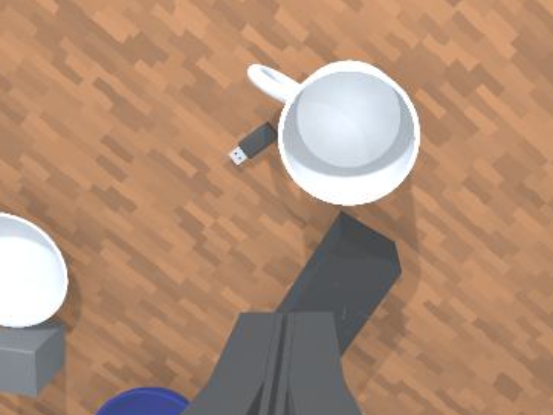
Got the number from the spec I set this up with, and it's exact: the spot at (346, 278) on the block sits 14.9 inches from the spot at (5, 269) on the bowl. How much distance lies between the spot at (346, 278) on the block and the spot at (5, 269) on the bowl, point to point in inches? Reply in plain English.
Straight-line distance, the spot at (346, 278) on the block to the spot at (5, 269) on the bowl: 14.9 inches.
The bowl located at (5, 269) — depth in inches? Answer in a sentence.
The z-distance from the camera to the bowl located at (5, 269) is 22.3 inches.
